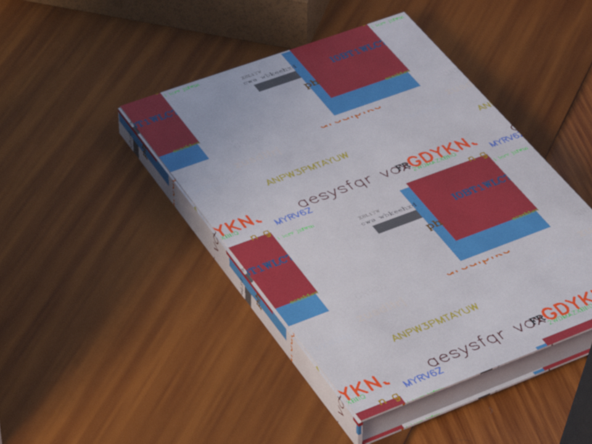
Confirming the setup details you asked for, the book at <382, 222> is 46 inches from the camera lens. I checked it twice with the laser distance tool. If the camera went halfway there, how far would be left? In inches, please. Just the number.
23
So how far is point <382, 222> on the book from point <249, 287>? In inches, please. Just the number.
3
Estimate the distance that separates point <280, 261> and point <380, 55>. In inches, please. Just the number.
7
